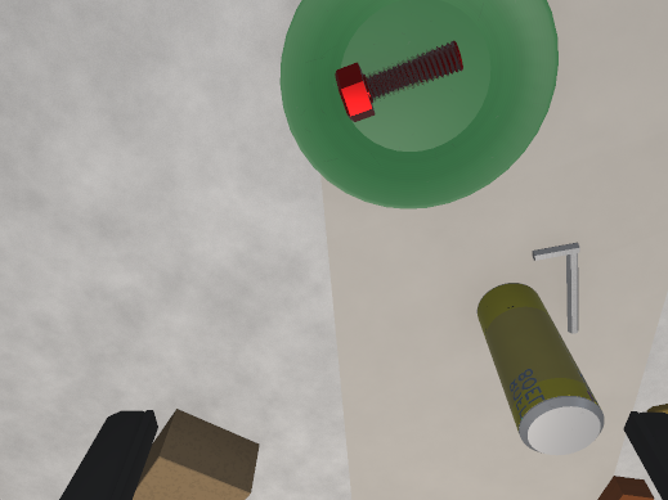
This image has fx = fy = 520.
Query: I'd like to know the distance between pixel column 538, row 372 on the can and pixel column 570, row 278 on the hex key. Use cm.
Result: The distance is about 11.3 cm.
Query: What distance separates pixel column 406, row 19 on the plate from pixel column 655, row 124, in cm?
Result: That's roughly 19.2 cm.
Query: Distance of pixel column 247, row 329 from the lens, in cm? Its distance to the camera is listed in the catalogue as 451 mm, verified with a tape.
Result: You said it's 45.1 cm.
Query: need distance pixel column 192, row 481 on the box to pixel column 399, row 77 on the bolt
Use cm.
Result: 38.5 cm
